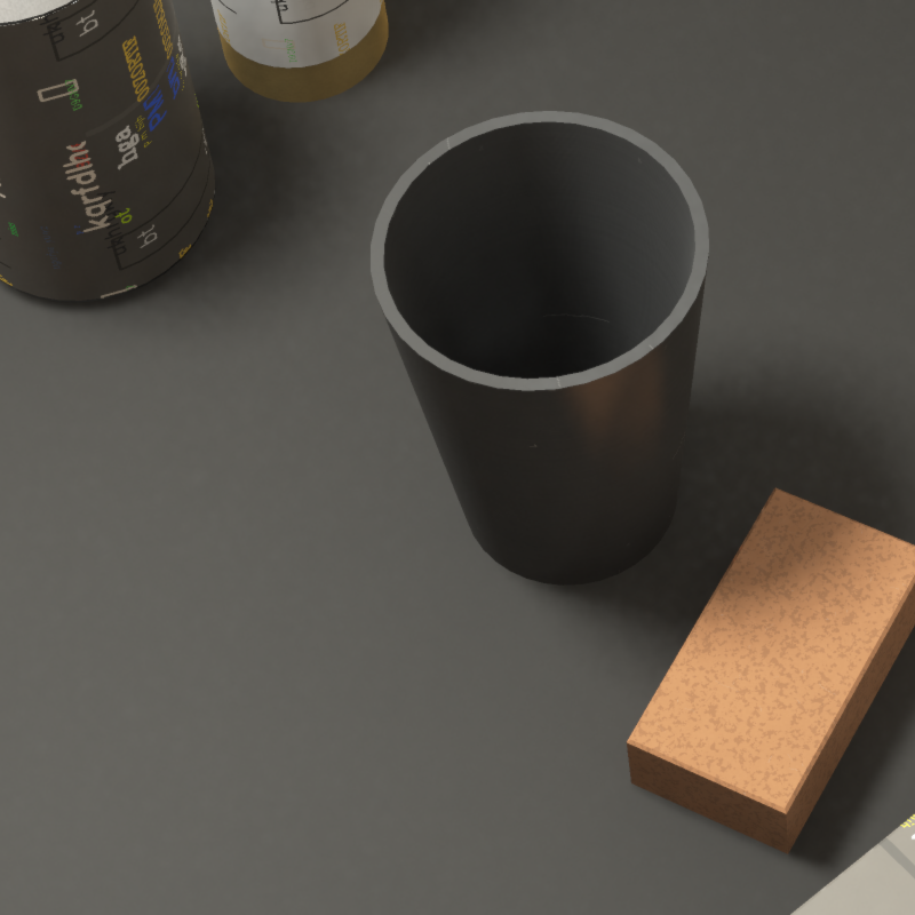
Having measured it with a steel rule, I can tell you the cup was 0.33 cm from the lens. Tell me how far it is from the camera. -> It looks closer to 88 cm, so I'd double-check that 0.33 cm.
